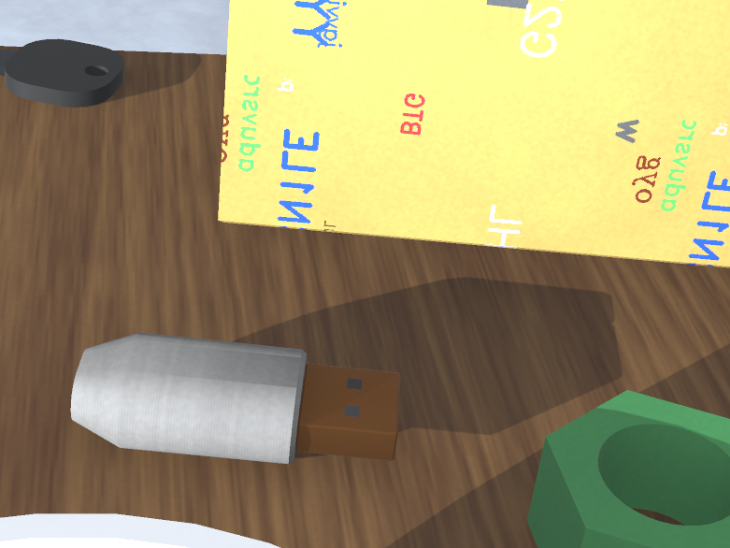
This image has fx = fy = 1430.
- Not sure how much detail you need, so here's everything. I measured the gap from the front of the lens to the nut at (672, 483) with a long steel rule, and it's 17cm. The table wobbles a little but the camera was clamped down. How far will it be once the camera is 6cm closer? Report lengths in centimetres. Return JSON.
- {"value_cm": 11}
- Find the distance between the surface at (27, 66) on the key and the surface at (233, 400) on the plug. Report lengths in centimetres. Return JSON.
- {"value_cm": 10.1}
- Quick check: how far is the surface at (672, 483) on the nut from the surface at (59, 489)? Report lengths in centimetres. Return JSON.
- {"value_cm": 7.2}
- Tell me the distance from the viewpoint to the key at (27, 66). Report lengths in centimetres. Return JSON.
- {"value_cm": 24.5}
